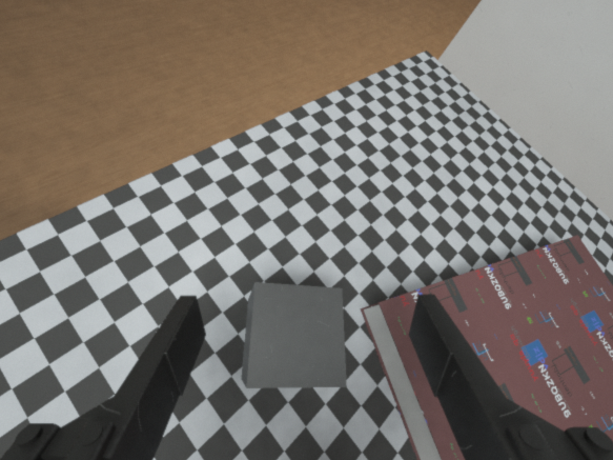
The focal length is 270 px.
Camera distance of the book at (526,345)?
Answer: around 20 centimetres
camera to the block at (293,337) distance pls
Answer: around 14 centimetres
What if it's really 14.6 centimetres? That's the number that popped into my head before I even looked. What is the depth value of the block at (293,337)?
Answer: around 14 centimetres
